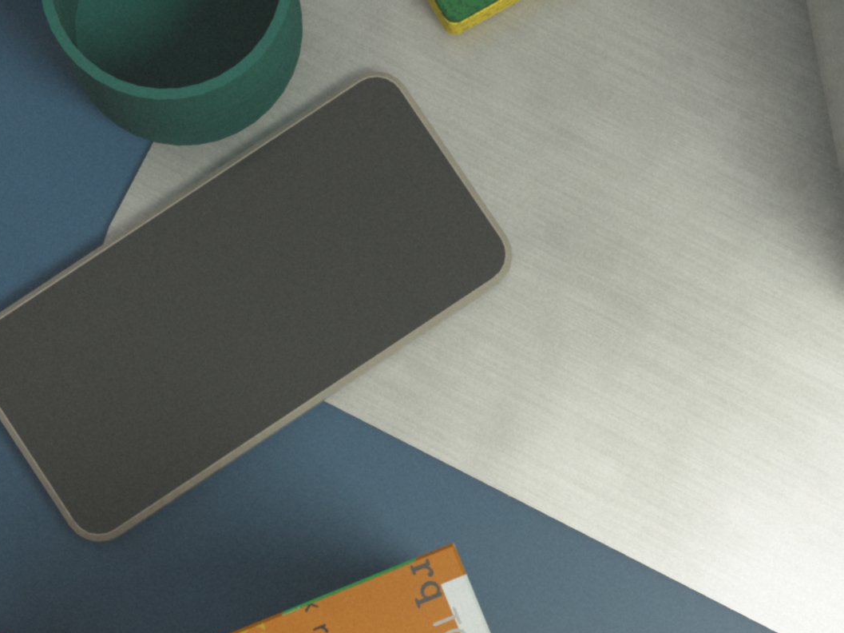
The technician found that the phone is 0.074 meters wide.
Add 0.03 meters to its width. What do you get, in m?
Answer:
That comes to 0.104 meters.
